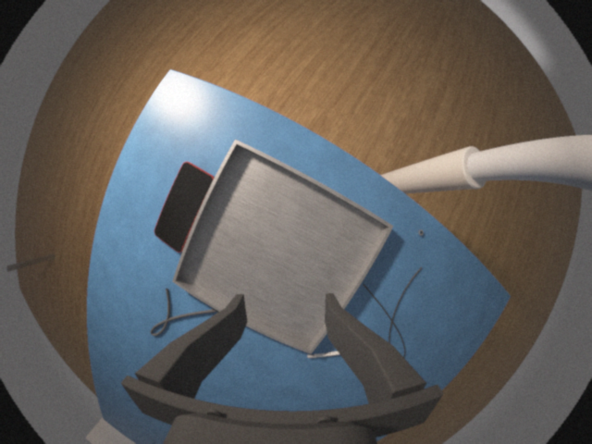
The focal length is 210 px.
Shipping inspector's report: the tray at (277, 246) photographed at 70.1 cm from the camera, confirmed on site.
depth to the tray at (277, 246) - 70.1 cm
